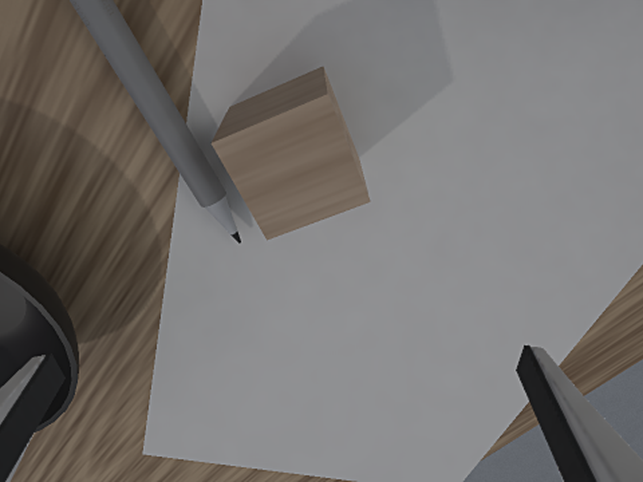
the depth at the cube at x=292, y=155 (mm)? 167mm
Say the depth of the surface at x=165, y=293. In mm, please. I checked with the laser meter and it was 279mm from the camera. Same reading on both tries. 279mm
